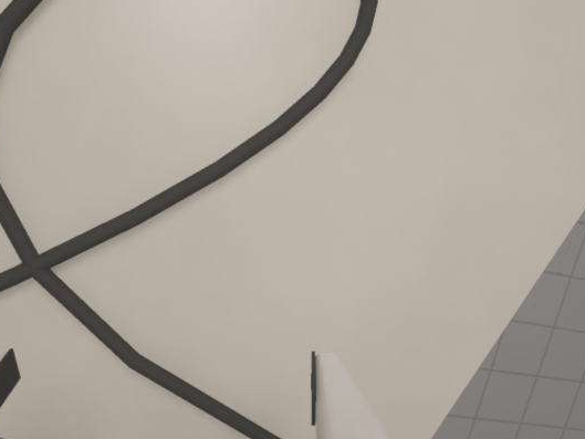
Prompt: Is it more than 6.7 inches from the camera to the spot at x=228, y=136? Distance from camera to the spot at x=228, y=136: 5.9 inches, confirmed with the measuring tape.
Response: No.

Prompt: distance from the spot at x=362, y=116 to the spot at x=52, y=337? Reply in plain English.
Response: As the crow flies, the spot at x=362, y=116 to the spot at x=52, y=337 is 4.3 inches.

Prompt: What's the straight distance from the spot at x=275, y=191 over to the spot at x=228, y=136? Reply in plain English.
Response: The 3D distance between the spot at x=275, y=191 and the spot at x=228, y=136 comes to 0.8 inches.

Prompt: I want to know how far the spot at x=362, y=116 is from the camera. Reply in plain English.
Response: The spot at x=362, y=116 sits 6.1 inches from the camera.

